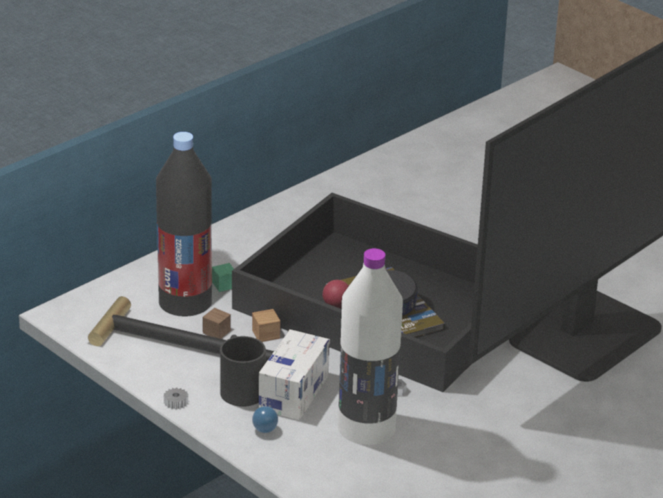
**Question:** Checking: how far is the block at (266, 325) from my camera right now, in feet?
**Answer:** 11

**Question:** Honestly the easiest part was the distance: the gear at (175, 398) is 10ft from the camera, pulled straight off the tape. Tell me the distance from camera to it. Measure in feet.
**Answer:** 10

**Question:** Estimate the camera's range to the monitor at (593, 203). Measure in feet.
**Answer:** 10

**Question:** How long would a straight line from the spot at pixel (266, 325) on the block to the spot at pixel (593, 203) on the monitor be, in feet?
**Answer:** 2

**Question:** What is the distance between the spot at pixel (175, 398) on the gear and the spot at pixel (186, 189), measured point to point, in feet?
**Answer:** 1

